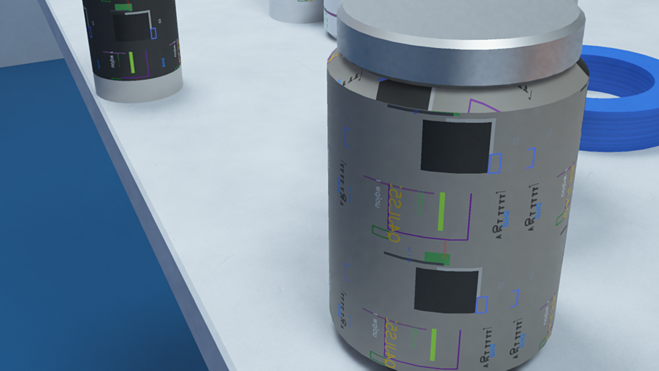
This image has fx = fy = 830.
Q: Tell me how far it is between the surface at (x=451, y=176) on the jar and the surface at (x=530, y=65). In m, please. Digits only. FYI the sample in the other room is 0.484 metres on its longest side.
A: 0.04
